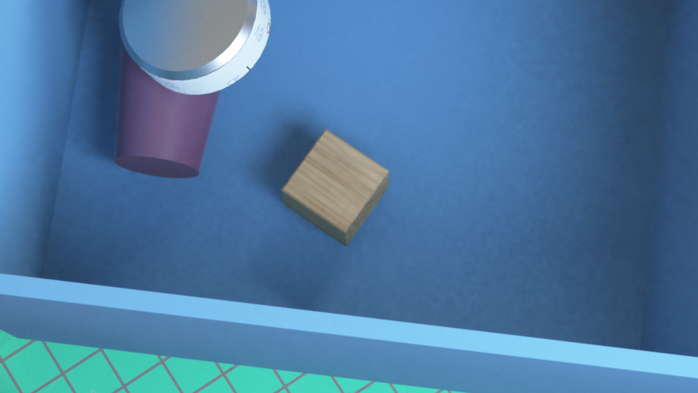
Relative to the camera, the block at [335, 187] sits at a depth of 899 millimeters.
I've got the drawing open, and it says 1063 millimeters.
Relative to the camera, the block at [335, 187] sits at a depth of 1063 millimeters.
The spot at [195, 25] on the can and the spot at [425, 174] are 224 millimeters apart.
